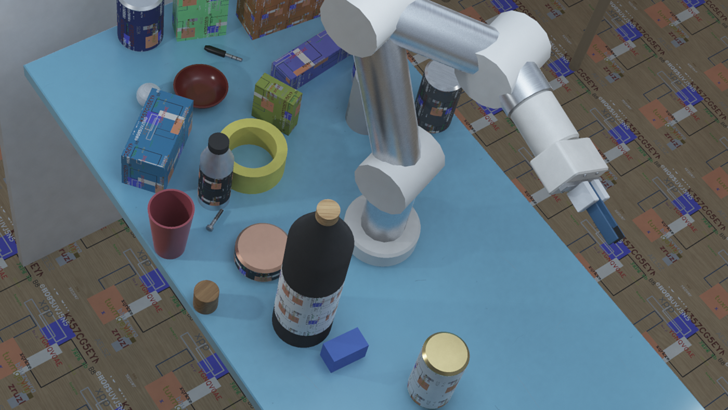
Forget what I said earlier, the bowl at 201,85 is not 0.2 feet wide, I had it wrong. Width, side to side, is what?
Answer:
0.3 feet
